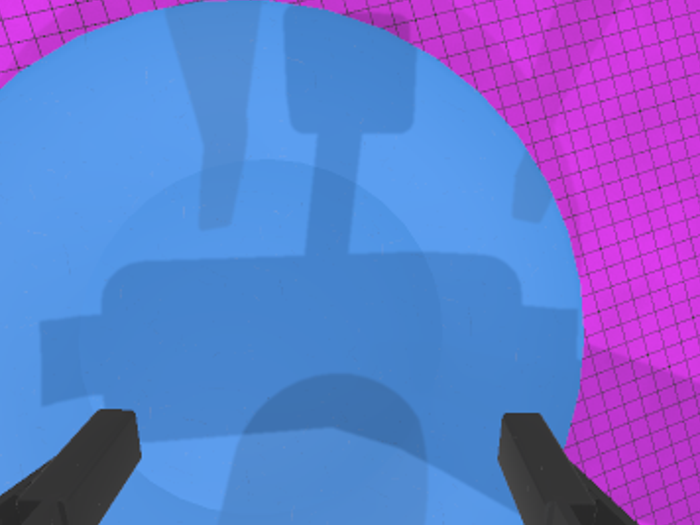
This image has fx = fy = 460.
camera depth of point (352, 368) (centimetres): 18.3
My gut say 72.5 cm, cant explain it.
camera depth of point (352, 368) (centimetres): 18.3
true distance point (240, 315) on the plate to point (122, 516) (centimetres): 8.2
